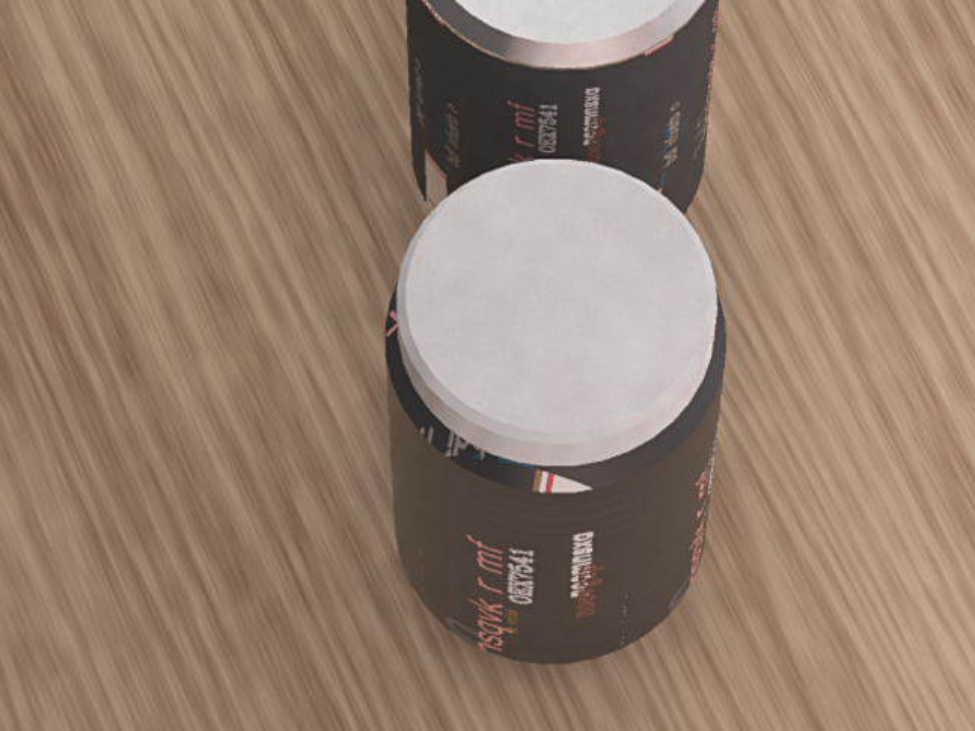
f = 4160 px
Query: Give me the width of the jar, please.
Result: about 2.8 inches
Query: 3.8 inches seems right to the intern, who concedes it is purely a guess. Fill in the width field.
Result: about 2.8 inches
